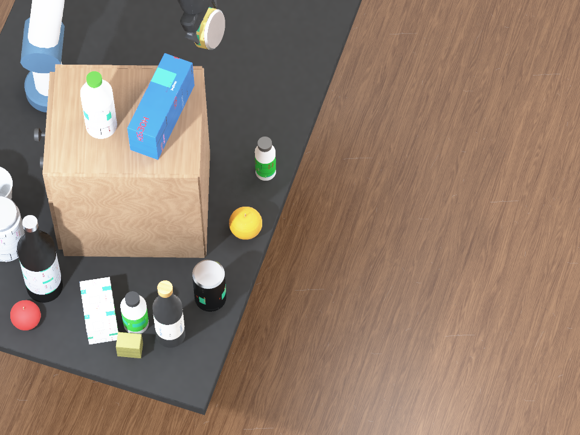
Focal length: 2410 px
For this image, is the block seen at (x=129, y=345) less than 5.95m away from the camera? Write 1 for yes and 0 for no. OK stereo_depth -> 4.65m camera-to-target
1
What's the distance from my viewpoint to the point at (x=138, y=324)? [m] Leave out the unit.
4.67
